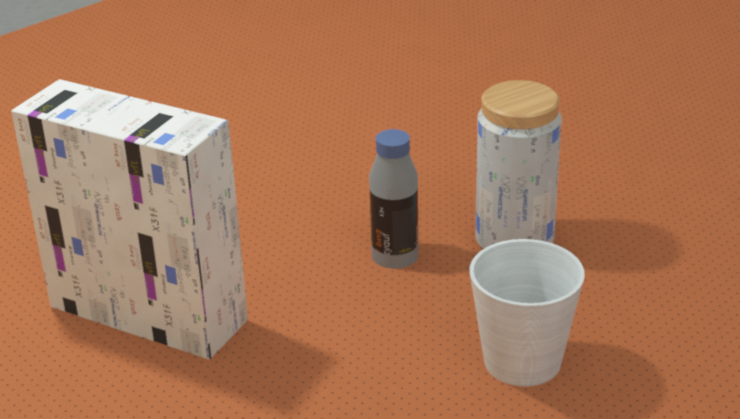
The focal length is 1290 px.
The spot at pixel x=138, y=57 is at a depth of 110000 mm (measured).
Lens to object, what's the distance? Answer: About 1573 mm, going by the photo. Is 110000 mm a typo?
